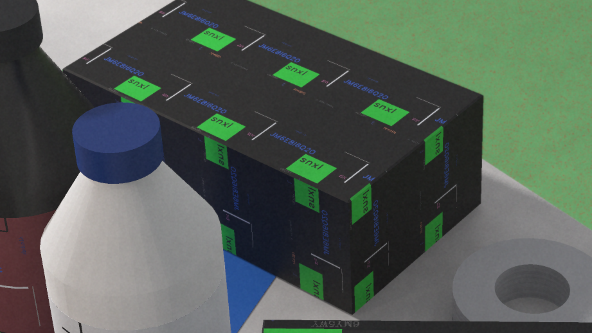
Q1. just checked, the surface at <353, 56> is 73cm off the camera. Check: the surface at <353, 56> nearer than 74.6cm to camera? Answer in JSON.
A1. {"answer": true}

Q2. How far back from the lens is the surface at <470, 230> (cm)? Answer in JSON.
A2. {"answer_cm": 72.4}

